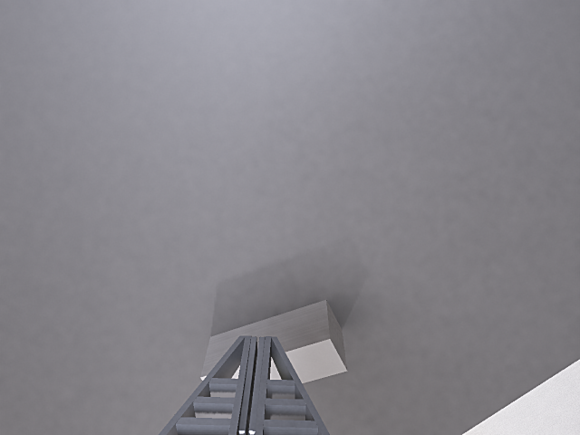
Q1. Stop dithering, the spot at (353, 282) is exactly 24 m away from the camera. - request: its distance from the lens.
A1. That 24 m doesn't fit this picture. I'd estimate 24 cm.

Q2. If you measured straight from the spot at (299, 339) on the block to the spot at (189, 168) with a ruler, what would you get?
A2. roughly 11 cm

